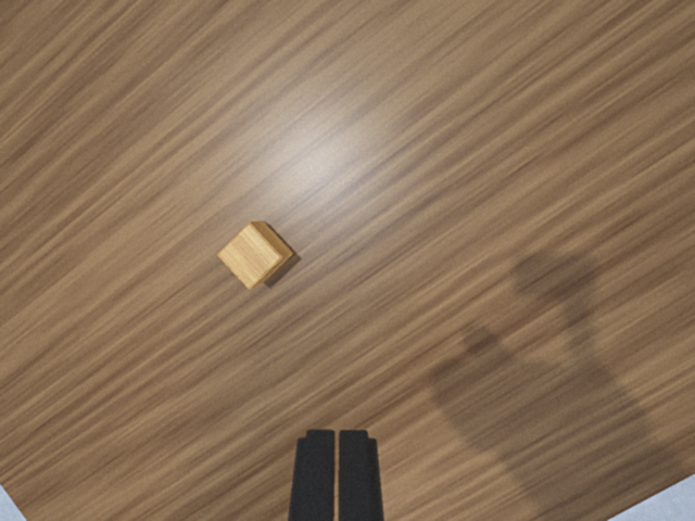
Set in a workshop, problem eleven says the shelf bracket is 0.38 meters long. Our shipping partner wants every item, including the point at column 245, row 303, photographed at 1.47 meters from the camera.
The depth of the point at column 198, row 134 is 0.32 meters.
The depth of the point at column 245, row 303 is 0.33 meters.
